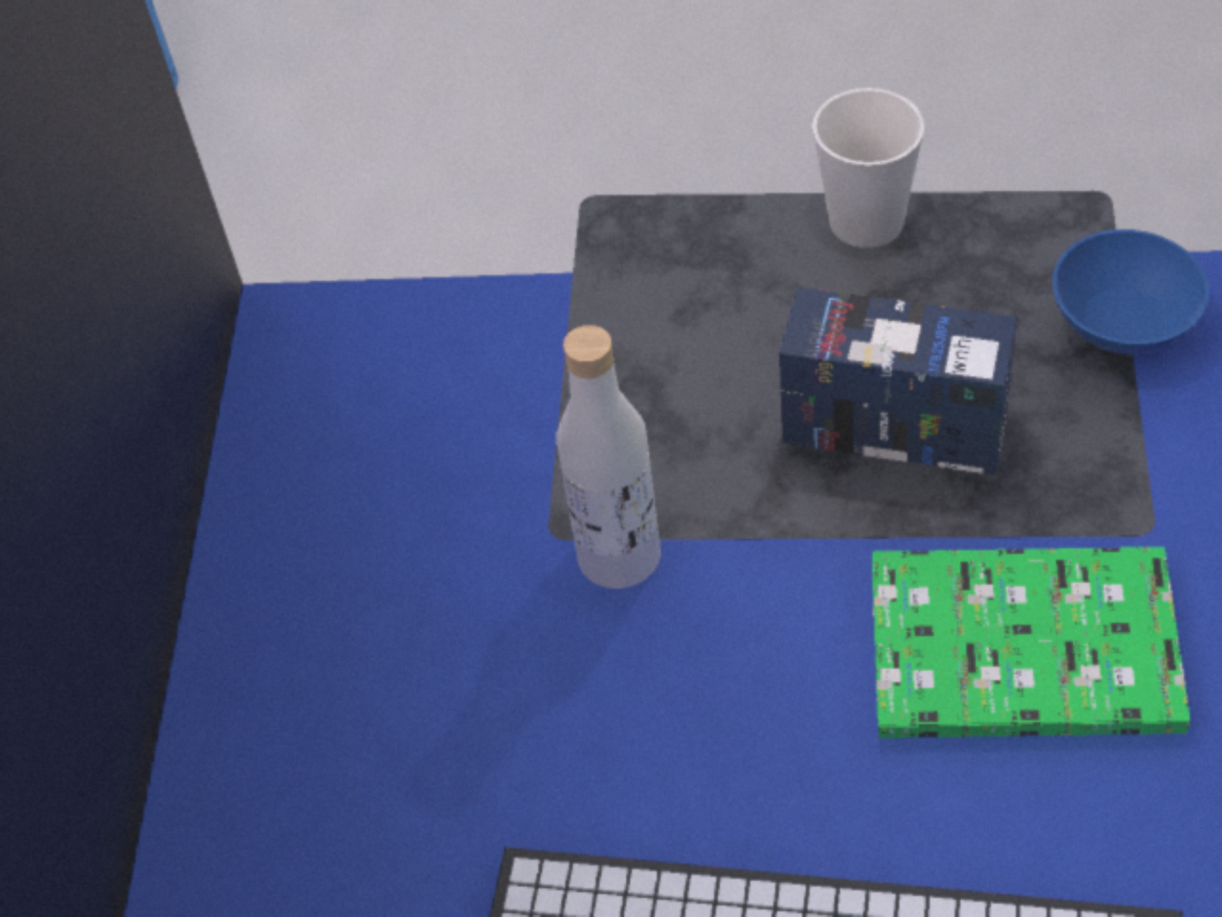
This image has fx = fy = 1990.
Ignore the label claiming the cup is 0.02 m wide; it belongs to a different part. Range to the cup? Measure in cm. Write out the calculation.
Actual size ≈ 7.4 cm
Endpoints: (820, 168), (915, 168)
Apparent size = 915 - 820 = 95 px
Distance = focal length × actual size / apparent size = 1990 × 7.4 / 95 = 155.0 cm
